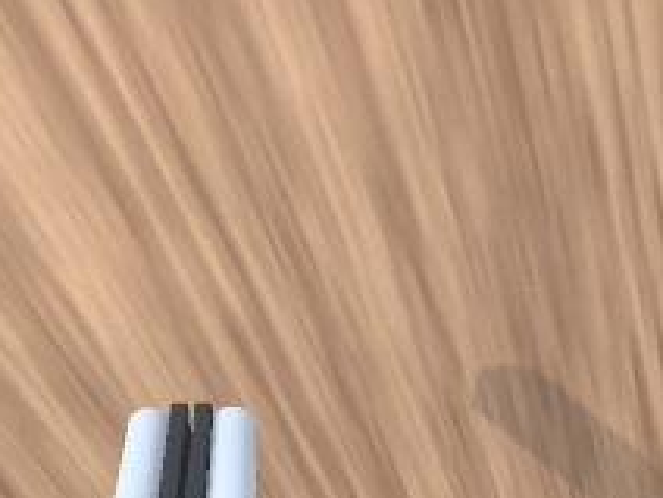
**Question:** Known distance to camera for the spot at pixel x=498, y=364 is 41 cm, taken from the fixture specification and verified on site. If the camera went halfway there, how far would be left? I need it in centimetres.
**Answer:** 20.5

